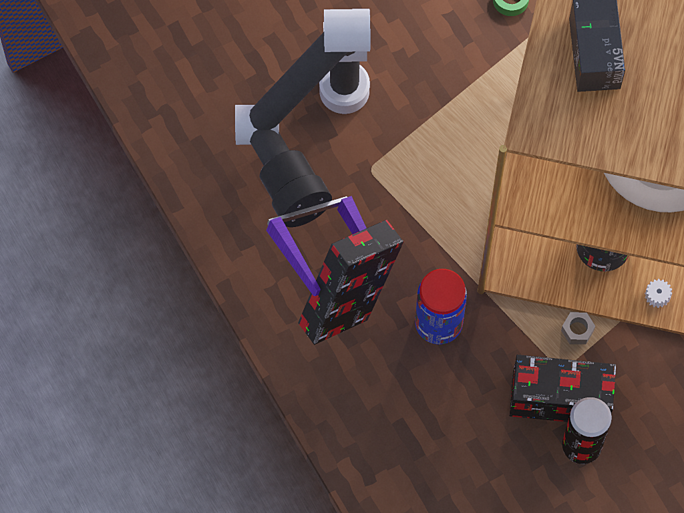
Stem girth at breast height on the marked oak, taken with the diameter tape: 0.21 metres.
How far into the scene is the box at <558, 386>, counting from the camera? About 3.49 metres.
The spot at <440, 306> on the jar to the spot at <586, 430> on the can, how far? Close to 0.25 metres.
